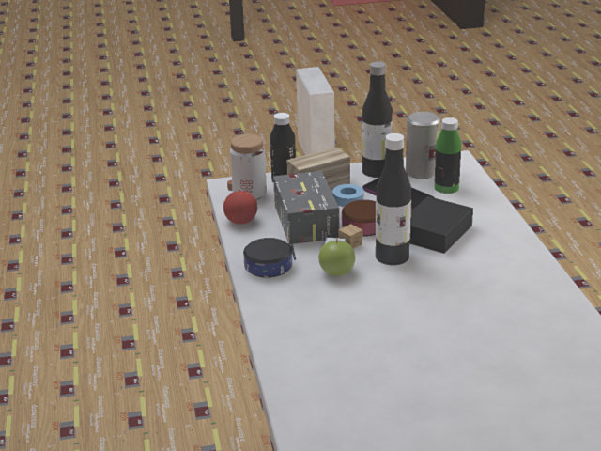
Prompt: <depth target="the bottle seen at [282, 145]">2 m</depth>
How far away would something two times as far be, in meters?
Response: 4

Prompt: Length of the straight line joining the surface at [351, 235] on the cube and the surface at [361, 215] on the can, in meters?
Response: 0.06

